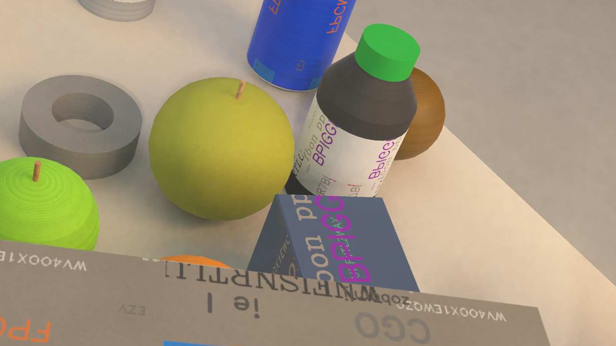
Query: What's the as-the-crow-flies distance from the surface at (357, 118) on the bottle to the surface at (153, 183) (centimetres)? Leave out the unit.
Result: 11.5
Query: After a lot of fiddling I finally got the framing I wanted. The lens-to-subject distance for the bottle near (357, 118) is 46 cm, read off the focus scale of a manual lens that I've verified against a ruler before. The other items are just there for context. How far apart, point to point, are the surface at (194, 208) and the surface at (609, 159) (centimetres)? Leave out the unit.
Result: 149
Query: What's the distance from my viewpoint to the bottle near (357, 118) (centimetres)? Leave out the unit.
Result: 46
